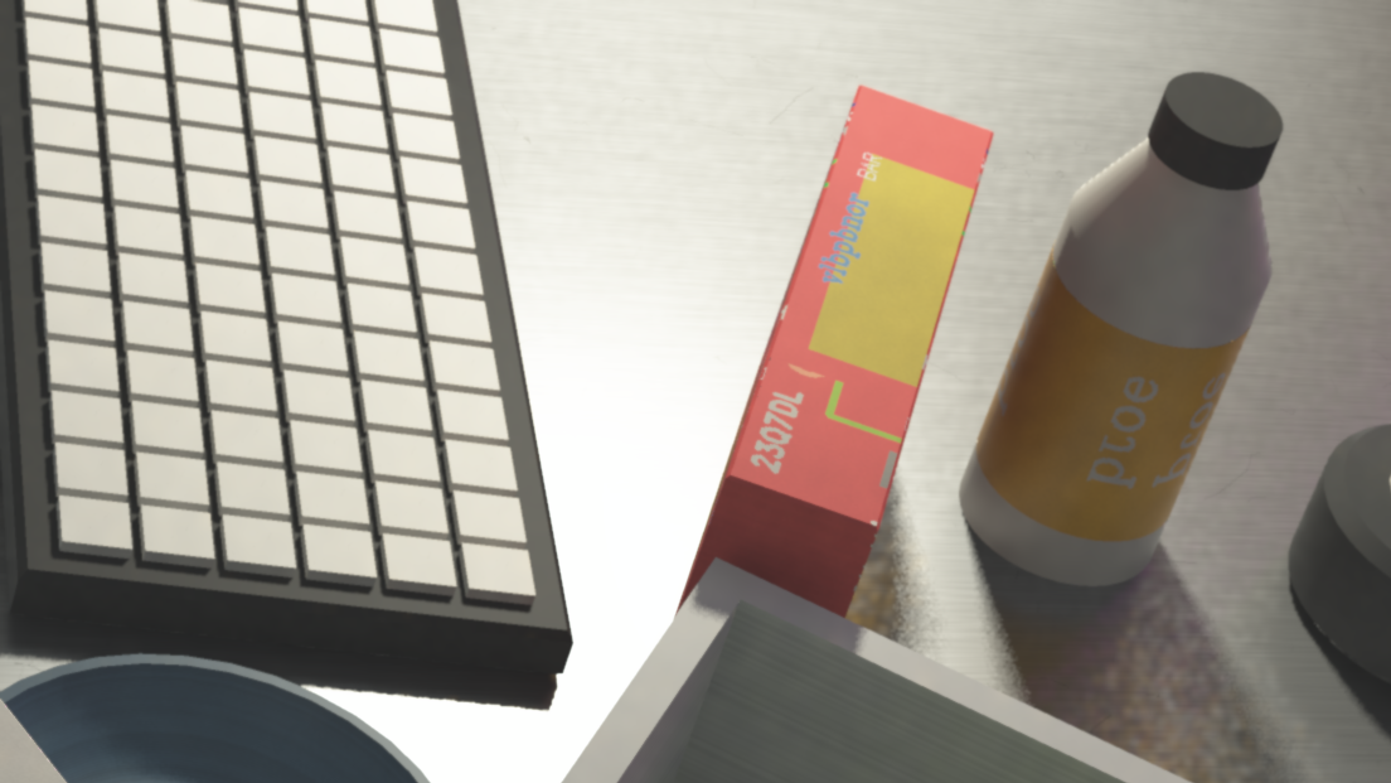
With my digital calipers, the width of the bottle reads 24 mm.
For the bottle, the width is 24 mm.
